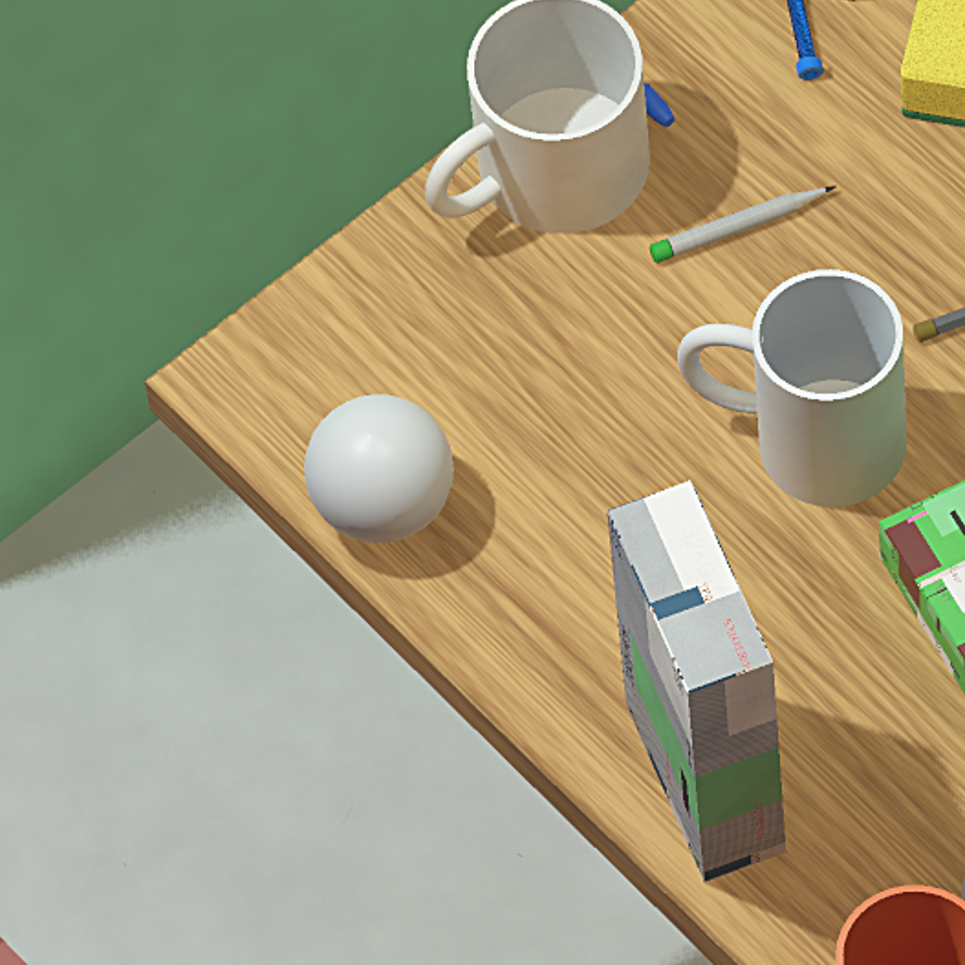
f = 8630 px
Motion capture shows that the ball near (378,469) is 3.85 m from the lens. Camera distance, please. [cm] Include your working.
Distance ~ 385.0 cm (as stated)
So the depth is 385.0 cm.
